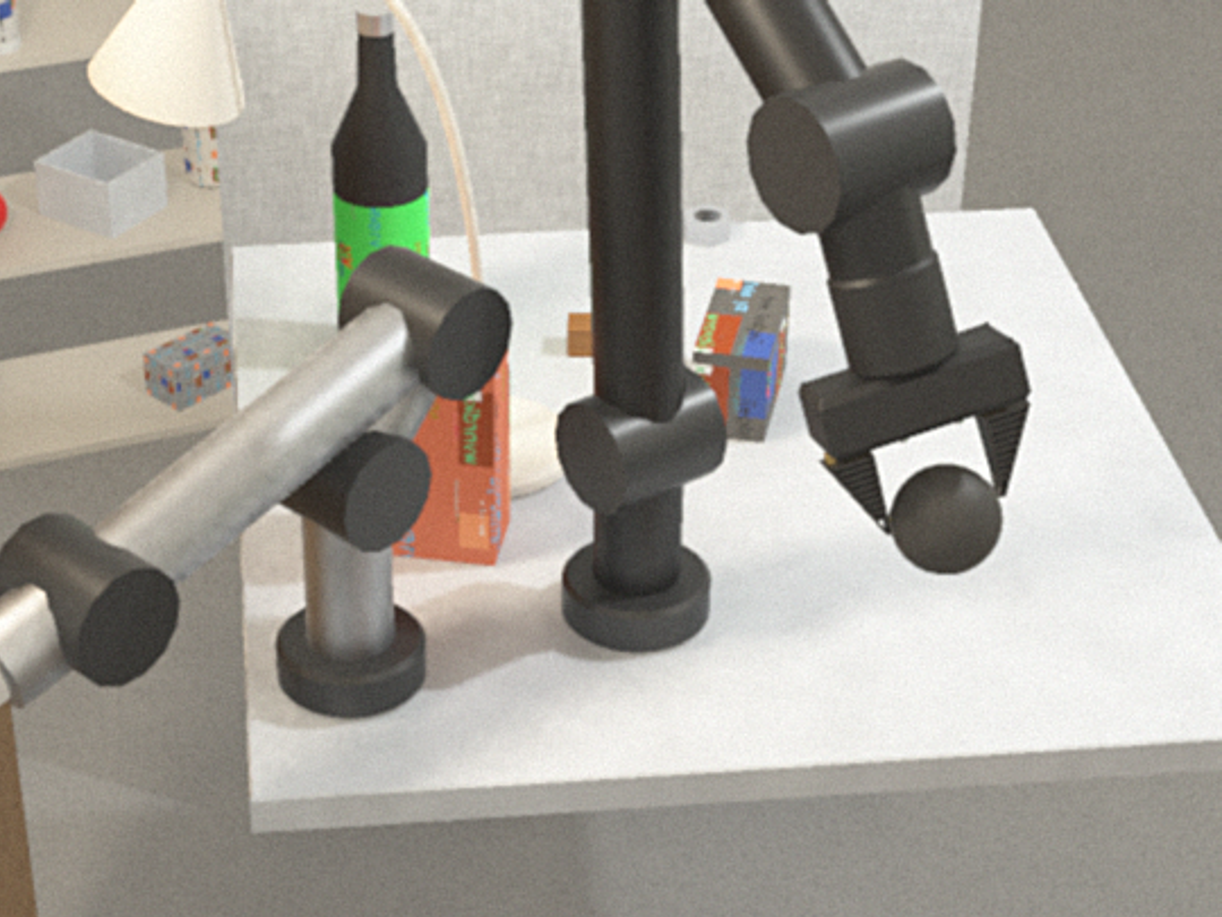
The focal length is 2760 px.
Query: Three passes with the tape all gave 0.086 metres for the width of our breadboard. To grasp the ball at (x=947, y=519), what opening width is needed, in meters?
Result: 0.06 metres
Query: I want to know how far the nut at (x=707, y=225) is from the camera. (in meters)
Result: 2.4 metres
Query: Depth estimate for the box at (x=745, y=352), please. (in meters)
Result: 2.11 metres
